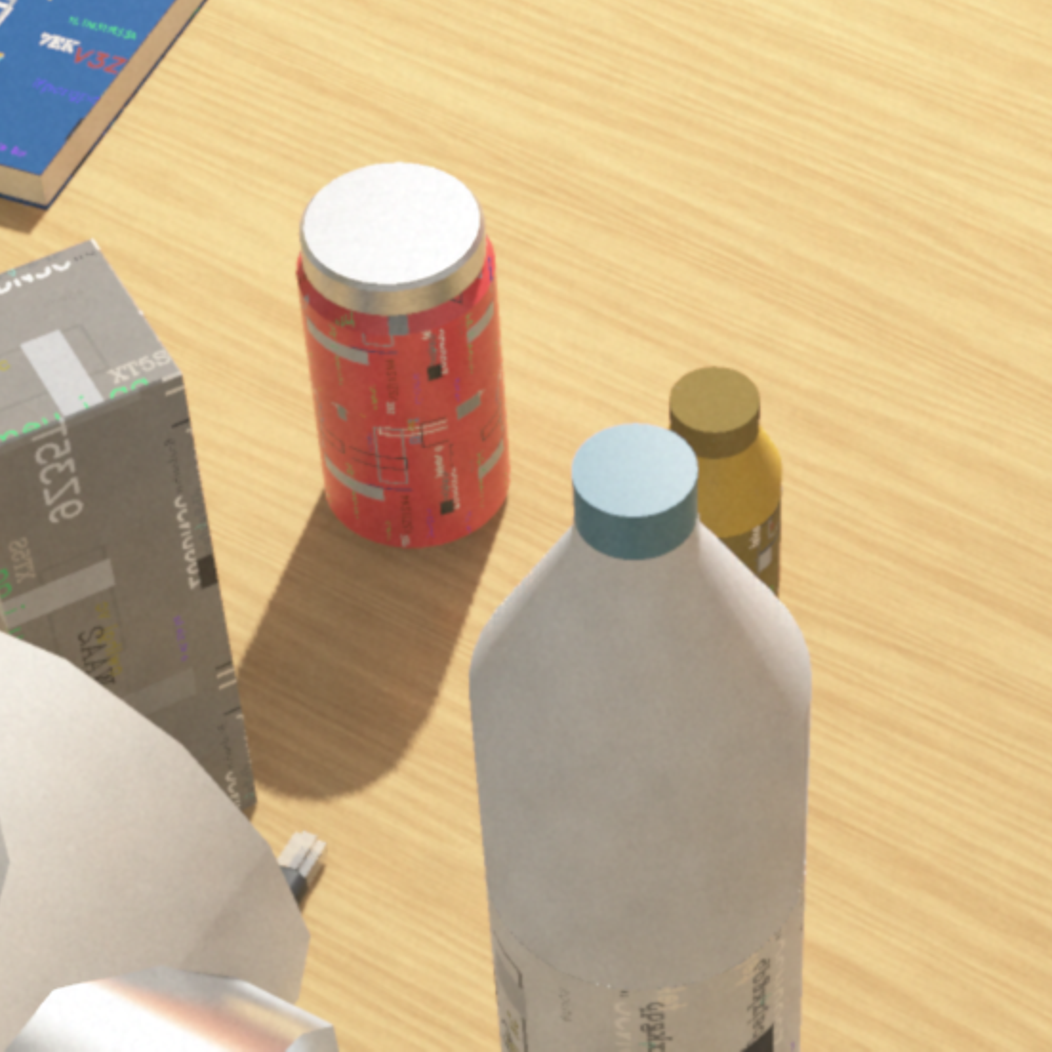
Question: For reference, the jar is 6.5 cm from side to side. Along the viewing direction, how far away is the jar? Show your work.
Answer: Physical span = 6.5 cm (from the question)
Opposite edges: (310, 365), (499, 344)
Apparent span = sqrt((499 - 310)**2 + (365 - 344)**2) = 190 px
Focal length ~ 3260 px
Depth = focal length * physical span / apparent span = 3260 * 6.5 / 190 = 111.5 cm
